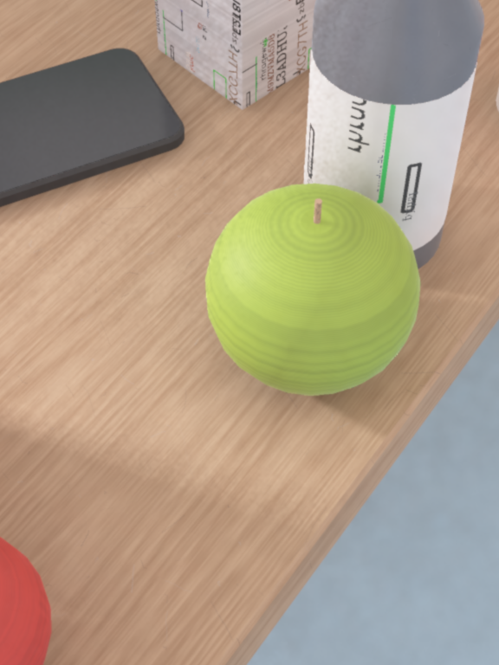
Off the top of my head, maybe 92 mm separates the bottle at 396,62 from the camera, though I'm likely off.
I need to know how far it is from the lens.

It's roughly 388 mm from the lens.

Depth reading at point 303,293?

387 mm.

